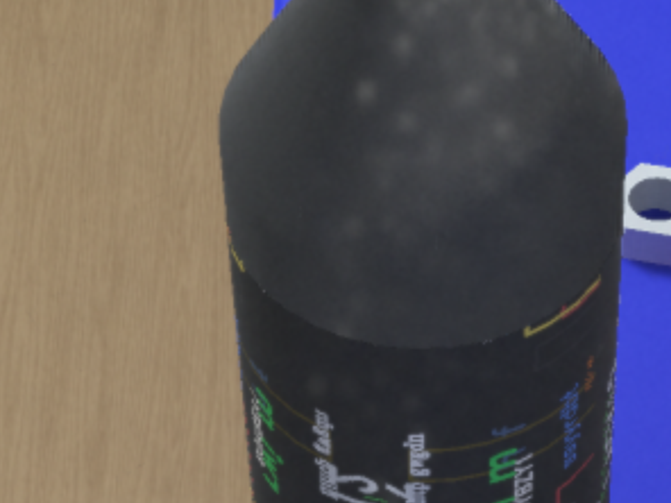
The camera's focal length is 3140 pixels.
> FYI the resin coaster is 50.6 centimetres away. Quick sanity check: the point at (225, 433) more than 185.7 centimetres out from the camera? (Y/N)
N
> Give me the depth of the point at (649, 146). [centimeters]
70.1
